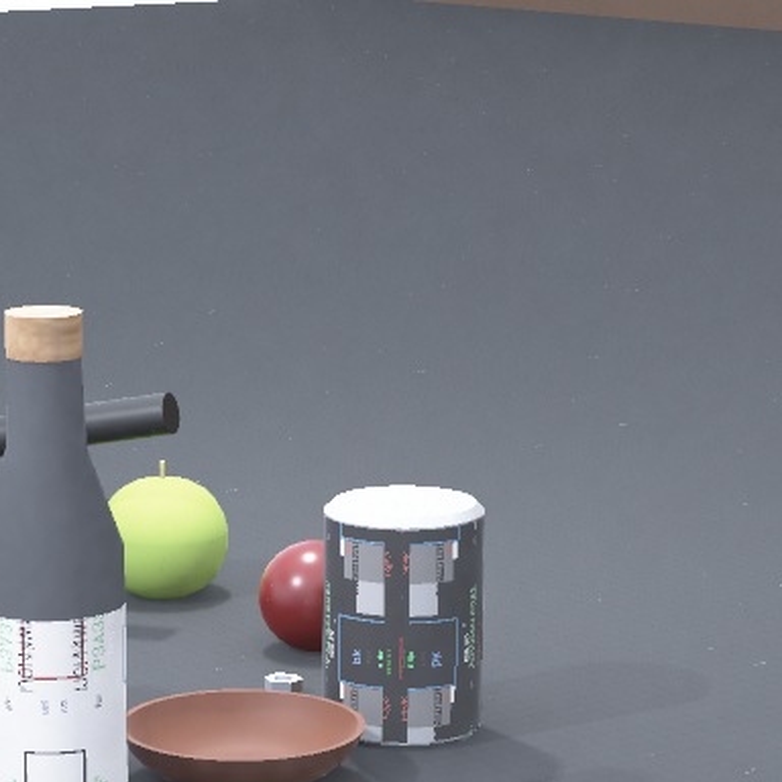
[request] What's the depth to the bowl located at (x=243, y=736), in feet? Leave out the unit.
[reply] 4.6
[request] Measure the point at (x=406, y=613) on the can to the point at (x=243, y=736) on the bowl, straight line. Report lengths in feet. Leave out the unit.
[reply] 0.3
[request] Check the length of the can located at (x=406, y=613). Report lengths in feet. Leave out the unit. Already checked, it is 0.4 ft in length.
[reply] 0.4
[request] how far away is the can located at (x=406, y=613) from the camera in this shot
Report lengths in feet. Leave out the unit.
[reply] 4.6
